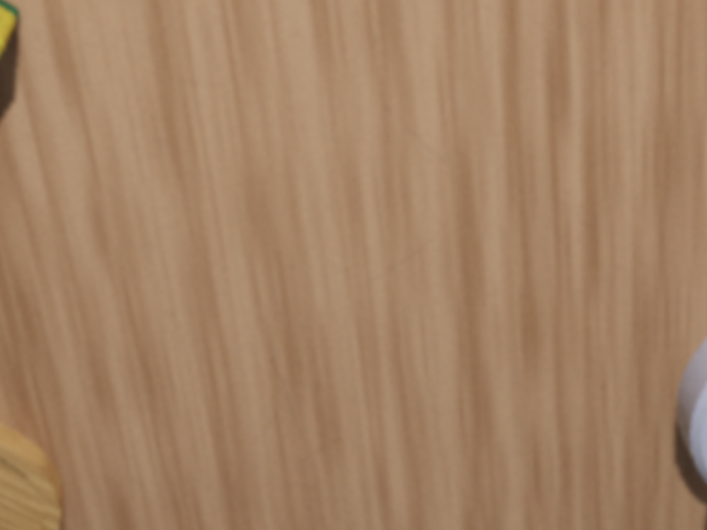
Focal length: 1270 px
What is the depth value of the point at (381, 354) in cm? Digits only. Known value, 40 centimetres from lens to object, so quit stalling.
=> 40
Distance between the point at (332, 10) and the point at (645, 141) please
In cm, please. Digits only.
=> 9.9
